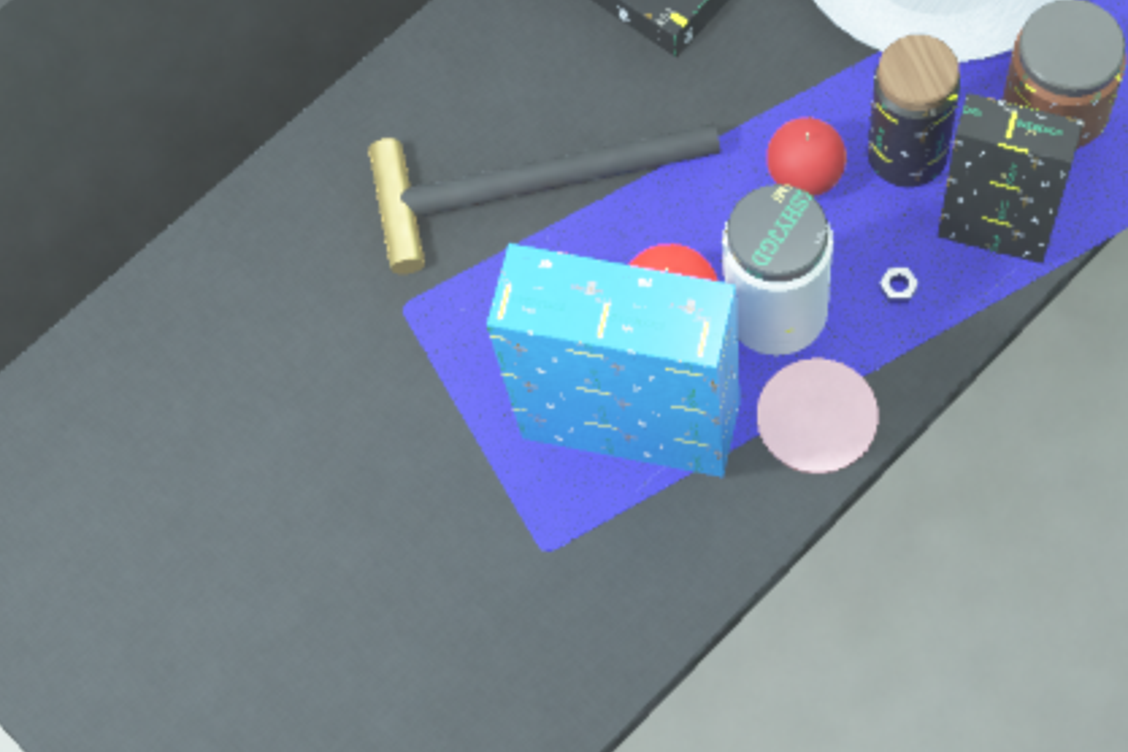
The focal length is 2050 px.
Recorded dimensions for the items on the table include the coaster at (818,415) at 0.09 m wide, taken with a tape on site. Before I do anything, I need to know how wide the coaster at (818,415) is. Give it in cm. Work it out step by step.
Actual size = 9.0 cm, as given
There's nothing to calculate: the width is 9.0 cm.
